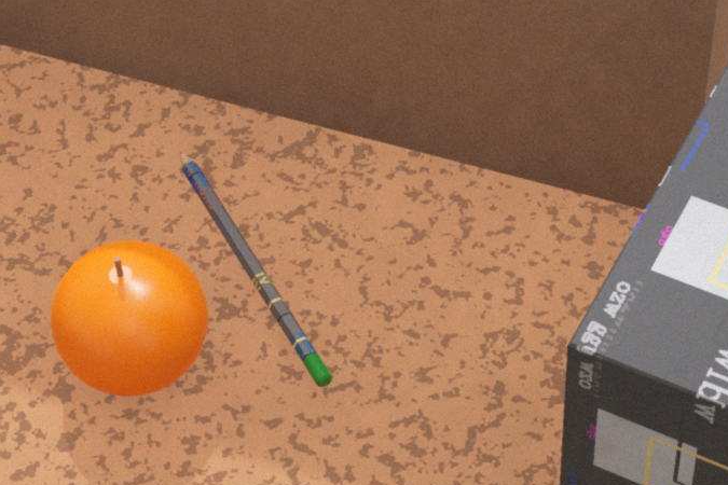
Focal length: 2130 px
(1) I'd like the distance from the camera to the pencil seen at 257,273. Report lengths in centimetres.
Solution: About 89.2 cm.
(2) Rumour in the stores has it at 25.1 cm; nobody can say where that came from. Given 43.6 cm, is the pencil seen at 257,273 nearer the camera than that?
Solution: no
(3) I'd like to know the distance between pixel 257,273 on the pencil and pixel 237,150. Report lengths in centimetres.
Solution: Just about 7.5 cm.
